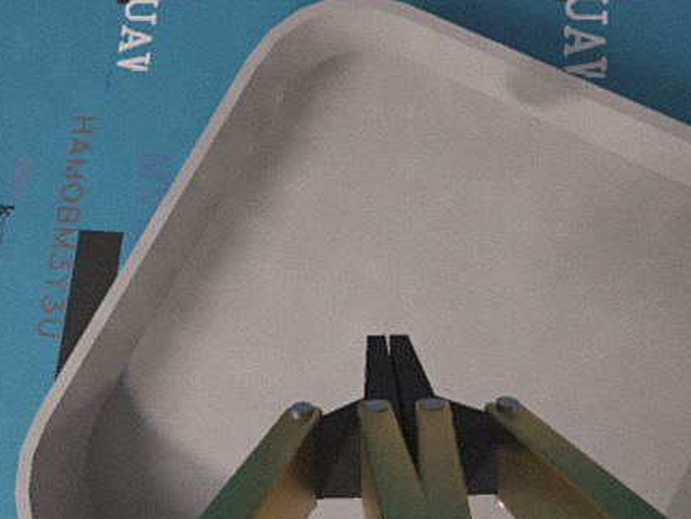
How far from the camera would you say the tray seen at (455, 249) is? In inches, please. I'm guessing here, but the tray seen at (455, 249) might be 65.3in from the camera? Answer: 9.3
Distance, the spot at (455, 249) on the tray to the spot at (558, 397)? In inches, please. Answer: 2.8
